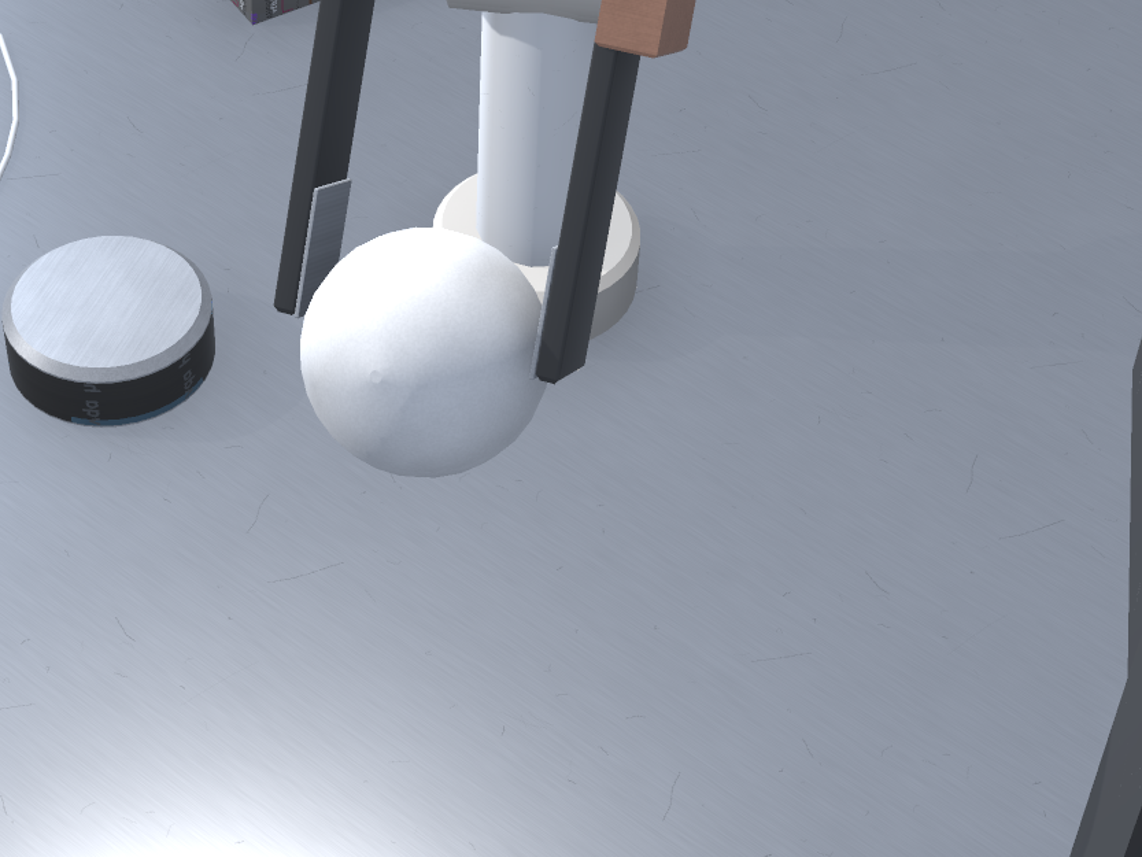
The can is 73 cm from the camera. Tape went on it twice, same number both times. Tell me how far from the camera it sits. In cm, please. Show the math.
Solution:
Distance ≈ 73.0 cm (from the question)
No estimate is needed, so the answer is 73.0 cm.
